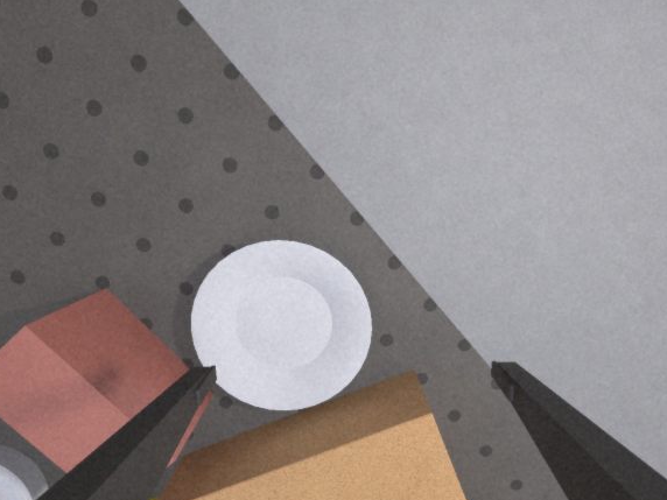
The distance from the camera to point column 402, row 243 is 99.1 cm.
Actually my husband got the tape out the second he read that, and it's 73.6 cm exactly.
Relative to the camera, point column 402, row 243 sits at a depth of 73.6 cm.
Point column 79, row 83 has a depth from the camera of 20.6 cm.
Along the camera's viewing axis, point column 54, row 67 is 20.5 cm out.
